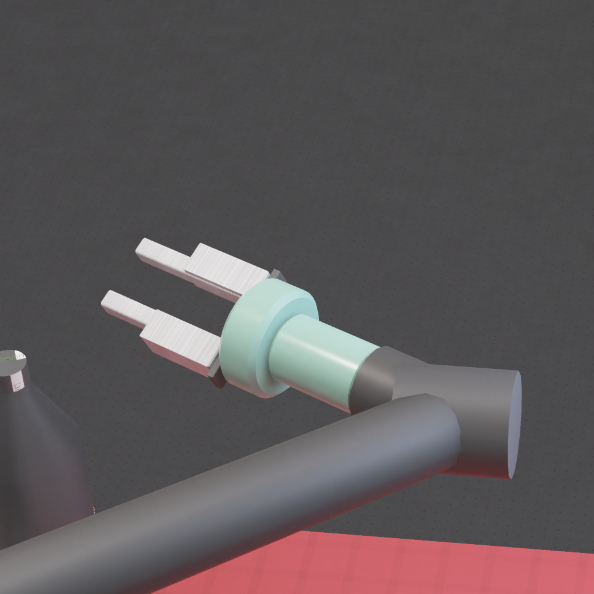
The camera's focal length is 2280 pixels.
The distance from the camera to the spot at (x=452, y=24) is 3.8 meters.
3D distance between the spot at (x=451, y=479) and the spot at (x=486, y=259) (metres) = 0.47
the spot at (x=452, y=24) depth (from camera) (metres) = 3.8
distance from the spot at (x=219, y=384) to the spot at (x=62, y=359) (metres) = 1.72
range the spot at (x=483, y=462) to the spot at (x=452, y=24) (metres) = 2.49
